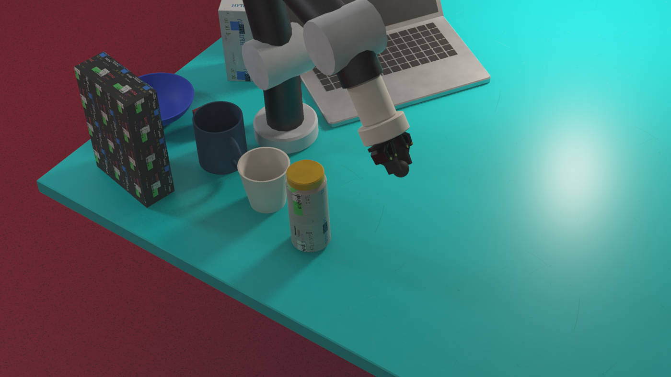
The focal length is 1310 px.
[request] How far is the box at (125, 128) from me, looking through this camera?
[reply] Approximately 2.1 meters.
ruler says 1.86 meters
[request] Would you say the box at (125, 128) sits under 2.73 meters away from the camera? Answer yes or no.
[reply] Yes.
